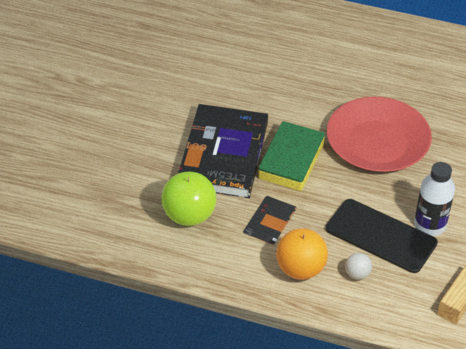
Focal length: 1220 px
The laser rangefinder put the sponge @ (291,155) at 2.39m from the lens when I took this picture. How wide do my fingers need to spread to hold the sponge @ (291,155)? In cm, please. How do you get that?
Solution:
Depth ≈ 239.0 cm (as stated)
Endpoints: (269, 145), (313, 165)
Span in the image = √((313 − 269)² + (165 − 145)²) = 48 px
Physical span = depth × span in the image / focal length = 239.0 × 48 / 1220 = 9.4 cm
